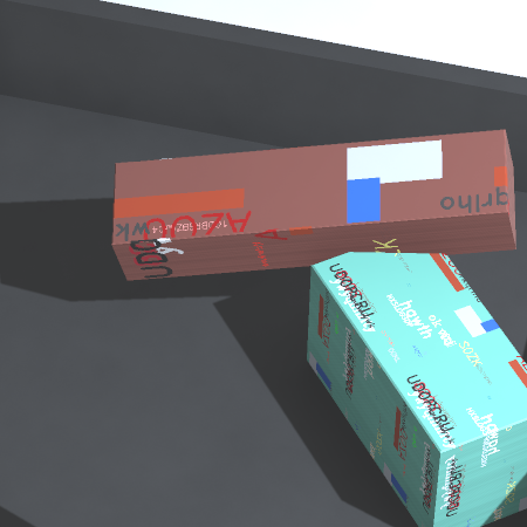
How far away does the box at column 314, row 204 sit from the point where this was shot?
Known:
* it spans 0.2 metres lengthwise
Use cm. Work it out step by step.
Physical size = 20.0 cm (as stated)
Edges: (113, 221), (513, 189)
Size in pixels = √((513 - 113)² + (221 - 189)²) = 401 px
Focal length ≈ 3160 px
Depth = focal length × physical size / size in pixels = 3160 × 20.0 / 401 = 157.6 cm
